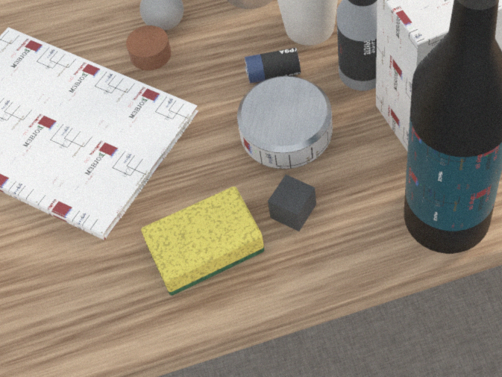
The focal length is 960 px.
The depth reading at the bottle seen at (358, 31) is 33.4 inches.
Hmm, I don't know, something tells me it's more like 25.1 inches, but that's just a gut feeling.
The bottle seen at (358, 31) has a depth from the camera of 33.4 inches.
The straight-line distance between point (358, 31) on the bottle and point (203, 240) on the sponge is 8.8 inches.
